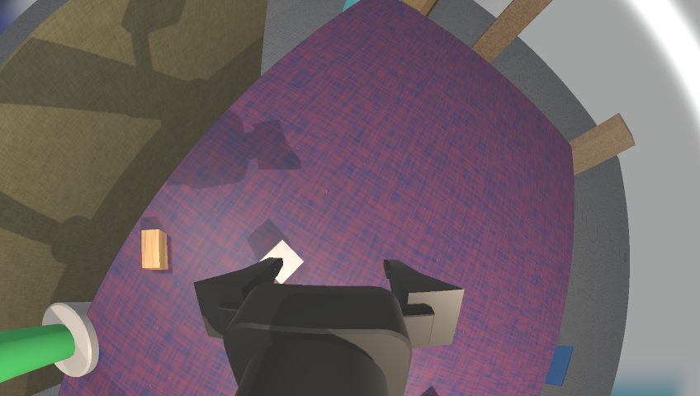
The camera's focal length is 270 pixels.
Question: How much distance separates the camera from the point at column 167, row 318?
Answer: 0.223 meters

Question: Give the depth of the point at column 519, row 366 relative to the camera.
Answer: 0.33 meters

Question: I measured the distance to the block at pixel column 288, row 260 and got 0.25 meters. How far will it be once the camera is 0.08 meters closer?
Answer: 0.17 meters

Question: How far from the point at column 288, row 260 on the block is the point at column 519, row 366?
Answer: 0.427 meters

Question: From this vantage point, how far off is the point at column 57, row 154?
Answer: 0.306 meters

